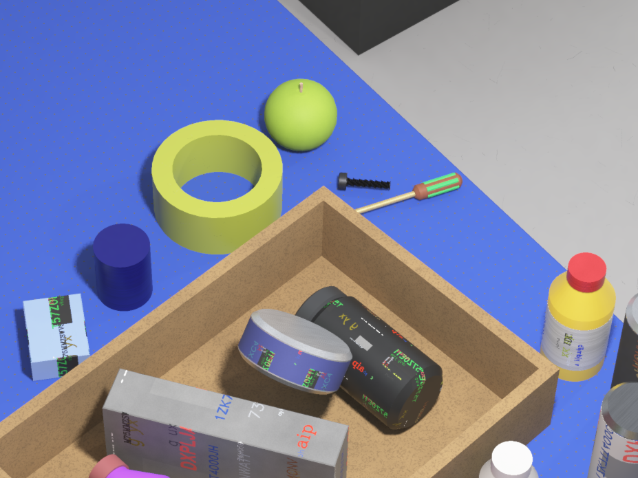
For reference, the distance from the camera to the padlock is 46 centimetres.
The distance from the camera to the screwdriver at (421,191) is 193 centimetres.
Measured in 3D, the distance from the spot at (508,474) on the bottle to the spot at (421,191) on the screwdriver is 36 centimetres.
